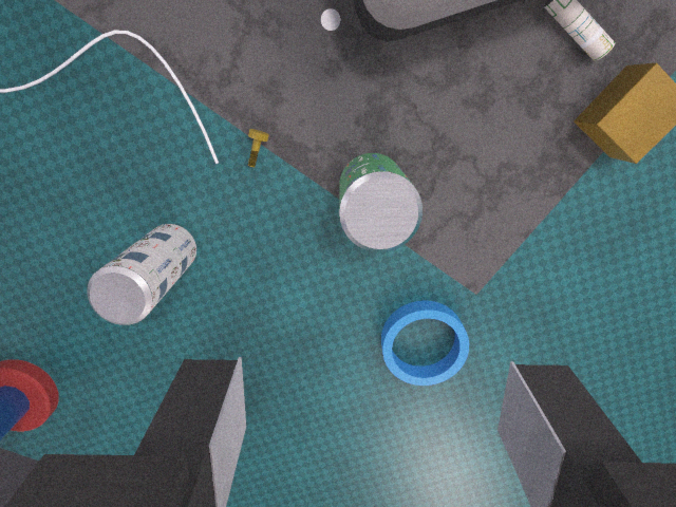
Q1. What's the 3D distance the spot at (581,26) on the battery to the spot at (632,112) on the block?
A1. The vector from the spot at (581,26) on the battery to the spot at (632,112) on the block has a length of 8.8 centimetres.

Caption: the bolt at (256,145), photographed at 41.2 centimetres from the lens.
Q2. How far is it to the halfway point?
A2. It works out to 20.6 centimetres.

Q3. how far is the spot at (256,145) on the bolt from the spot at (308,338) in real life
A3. The 3D distance between the spot at (256,145) on the bolt and the spot at (308,338) comes to 20.7 centimetres.

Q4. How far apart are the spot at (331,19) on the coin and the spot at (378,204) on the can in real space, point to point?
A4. Measured point to point, the spot at (331,19) on the coin and the spot at (378,204) on the can are 17.5 centimetres apart.

